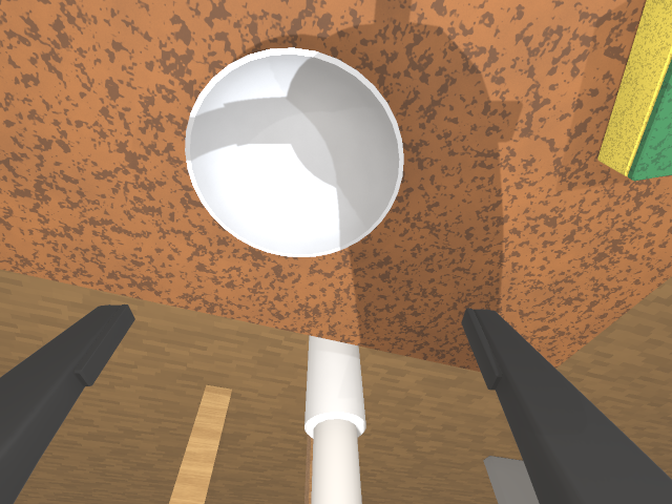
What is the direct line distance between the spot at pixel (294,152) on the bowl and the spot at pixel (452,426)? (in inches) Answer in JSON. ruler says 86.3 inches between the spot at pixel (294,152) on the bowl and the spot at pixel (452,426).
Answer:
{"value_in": 86.3}
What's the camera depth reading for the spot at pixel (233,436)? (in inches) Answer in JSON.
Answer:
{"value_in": 78.1}
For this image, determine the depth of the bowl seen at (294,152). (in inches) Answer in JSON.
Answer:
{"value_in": 8.8}
